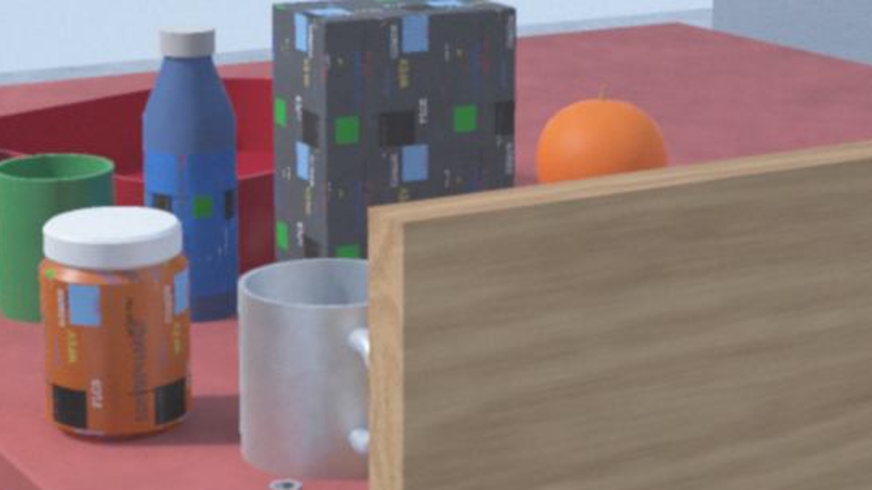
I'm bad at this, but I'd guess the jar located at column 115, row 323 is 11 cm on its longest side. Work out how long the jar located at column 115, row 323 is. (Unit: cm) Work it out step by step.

Distance ≈ 98.9 cm
Opposite edges: (110, 207), (121, 441)
Span in pixels = √((121 − 110)² + (441 − 207)²) = 234 px
Focal length ≈ 2170 px
Physical span = distance × span in pixels / focal length = 98.9 × 234 / 2170 = 10.7 cm
